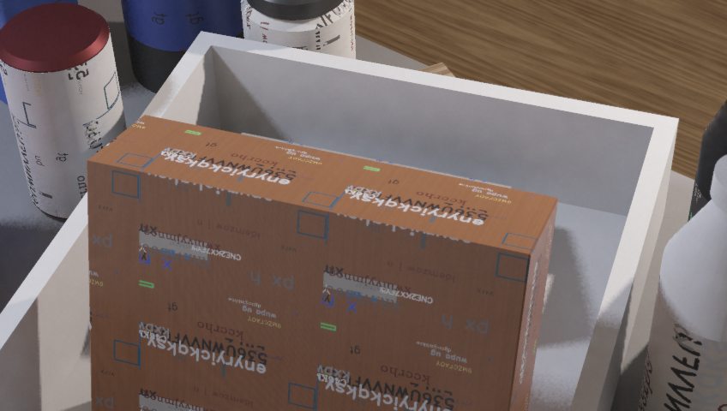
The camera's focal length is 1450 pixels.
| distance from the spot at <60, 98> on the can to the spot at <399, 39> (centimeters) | 157.7 |
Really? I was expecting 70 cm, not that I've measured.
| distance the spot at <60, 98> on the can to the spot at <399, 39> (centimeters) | 157.7 |
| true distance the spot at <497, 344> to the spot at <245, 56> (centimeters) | 32.7 |
